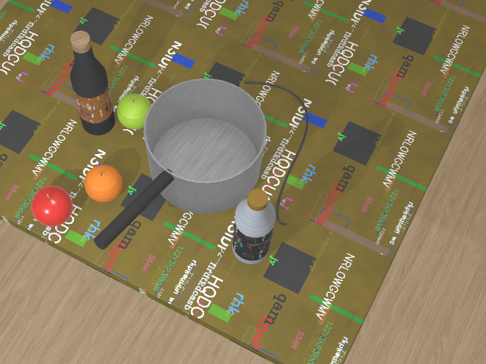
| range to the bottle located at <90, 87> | 124 cm. |
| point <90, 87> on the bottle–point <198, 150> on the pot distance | 23 cm. |
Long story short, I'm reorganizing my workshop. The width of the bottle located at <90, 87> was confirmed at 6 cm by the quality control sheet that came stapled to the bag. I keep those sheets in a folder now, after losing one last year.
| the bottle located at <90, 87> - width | 6 cm. |
